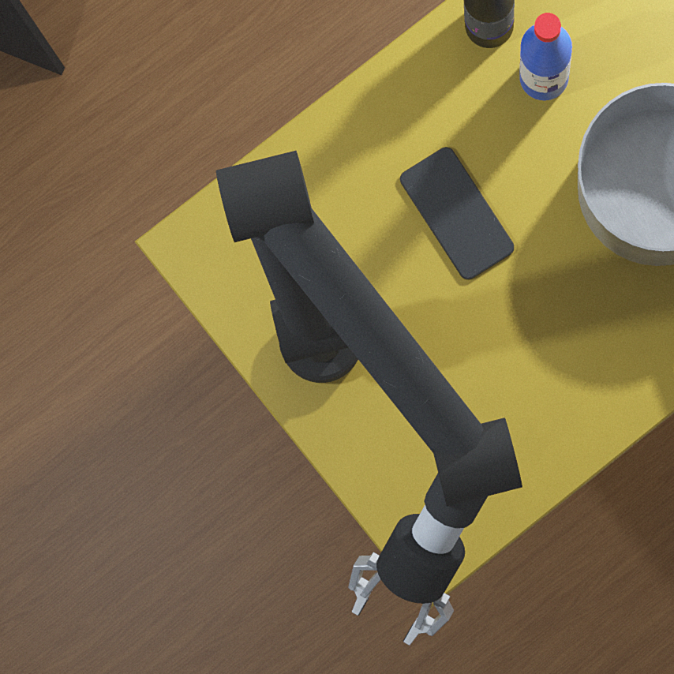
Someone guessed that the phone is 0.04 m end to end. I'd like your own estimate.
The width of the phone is 0.07 m.
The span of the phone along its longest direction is 0.15 m.
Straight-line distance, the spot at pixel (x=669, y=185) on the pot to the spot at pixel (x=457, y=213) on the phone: 0.26 m.
